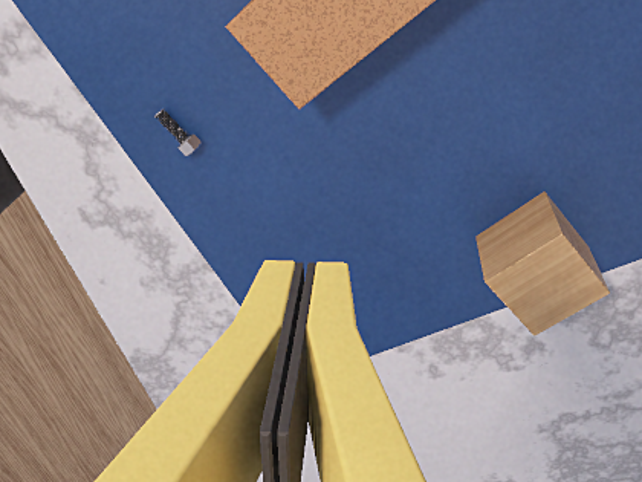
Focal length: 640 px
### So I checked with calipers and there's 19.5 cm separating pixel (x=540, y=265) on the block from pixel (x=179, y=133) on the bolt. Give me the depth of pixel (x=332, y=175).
About 35 cm

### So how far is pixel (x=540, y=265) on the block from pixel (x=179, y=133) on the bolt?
19.5 cm

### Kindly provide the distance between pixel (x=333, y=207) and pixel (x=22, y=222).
About 104.6 cm

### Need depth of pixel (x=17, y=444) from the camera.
About 158.1 cm

